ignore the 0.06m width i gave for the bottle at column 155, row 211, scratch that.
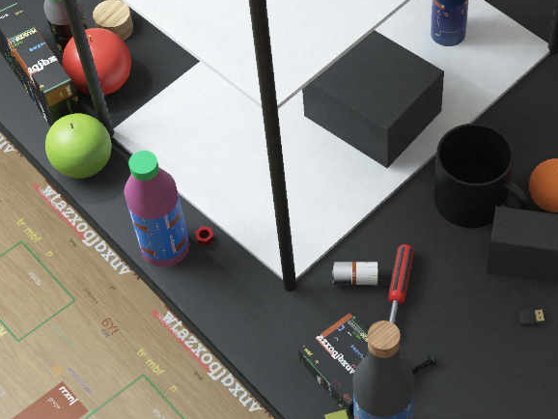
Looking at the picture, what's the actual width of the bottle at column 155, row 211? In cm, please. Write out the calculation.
Distance ~ 142.6 cm
Opposite edges: (130, 214), (180, 202)
Size in pixels = sqrt((180 - 130)**2 + (214 - 202)**2) = 51 px
Focal length ~ 1310 px
Physical size = distance * size in pixels / focal length = 142.6 * 51 / 1310 = 5.6 cm
